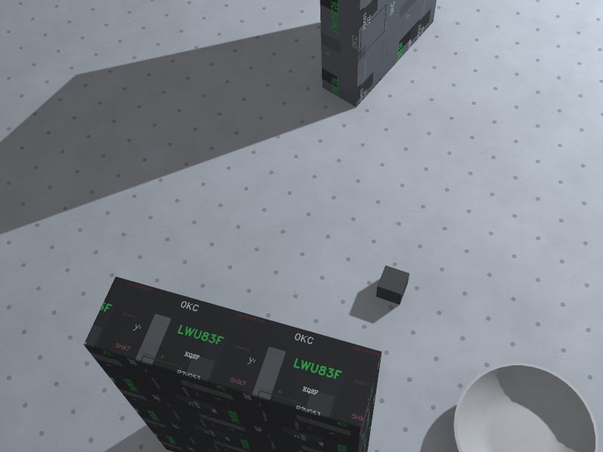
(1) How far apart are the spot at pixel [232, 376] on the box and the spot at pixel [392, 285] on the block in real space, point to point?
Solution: Roughly 36.9 centimetres in a straight line.
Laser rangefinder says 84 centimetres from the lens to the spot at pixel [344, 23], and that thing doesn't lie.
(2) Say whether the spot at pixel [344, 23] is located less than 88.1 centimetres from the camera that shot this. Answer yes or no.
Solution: yes
